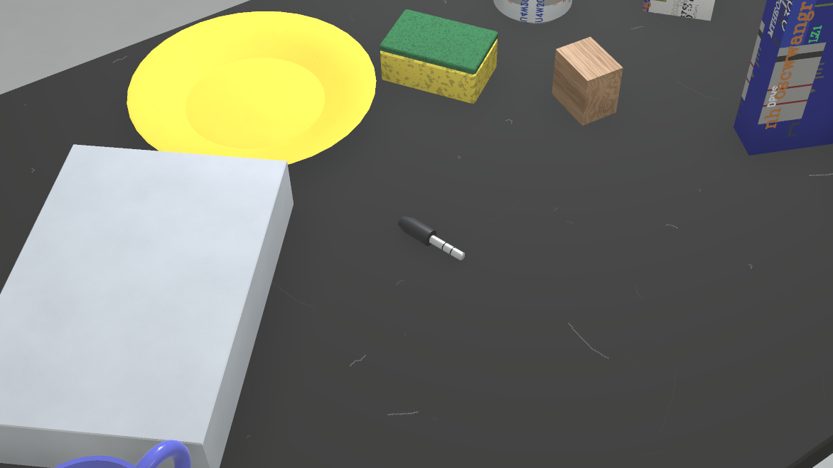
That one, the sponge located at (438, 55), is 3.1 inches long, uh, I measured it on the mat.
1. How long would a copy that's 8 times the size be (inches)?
24.8 inches.
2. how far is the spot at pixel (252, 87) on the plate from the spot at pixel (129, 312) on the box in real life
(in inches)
9 inches.
